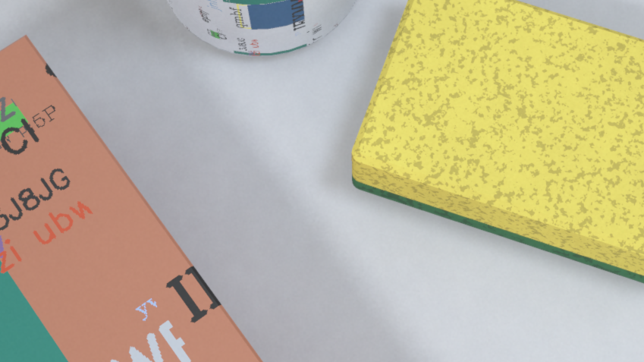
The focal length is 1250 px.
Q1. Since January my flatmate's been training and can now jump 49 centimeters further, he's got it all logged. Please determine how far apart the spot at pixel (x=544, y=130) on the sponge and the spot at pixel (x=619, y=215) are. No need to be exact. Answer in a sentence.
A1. Going straight from the spot at pixel (x=544, y=130) on the sponge to the spot at pixel (x=619, y=215) covers 3 centimeters.

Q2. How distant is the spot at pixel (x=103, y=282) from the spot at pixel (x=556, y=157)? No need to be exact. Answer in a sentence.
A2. A straight line from the spot at pixel (x=556, y=157) to the spot at pixel (x=103, y=282) would be 13 centimeters long.

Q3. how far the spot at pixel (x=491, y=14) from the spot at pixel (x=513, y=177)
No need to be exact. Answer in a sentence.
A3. From the spot at pixel (x=491, y=14) to the spot at pixel (x=513, y=177) it is 5 centimeters.

